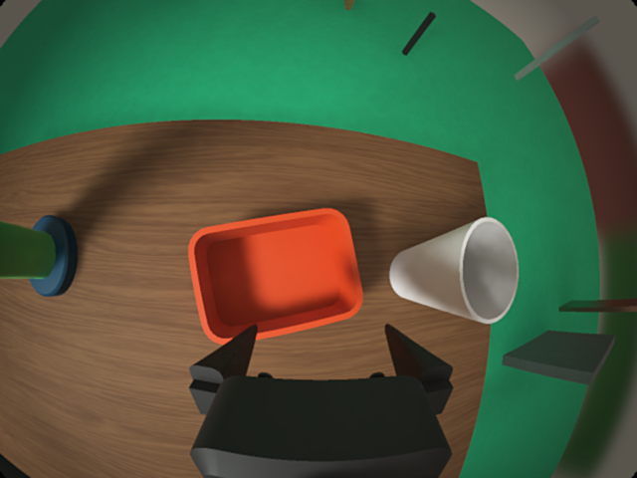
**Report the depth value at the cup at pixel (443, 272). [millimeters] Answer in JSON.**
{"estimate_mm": 154}

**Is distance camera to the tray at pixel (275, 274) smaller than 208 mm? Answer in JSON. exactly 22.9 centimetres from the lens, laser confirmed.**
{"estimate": false}

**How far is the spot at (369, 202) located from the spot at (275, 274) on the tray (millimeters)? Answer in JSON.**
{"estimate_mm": 129}

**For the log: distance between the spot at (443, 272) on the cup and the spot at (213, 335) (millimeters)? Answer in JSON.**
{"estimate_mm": 178}

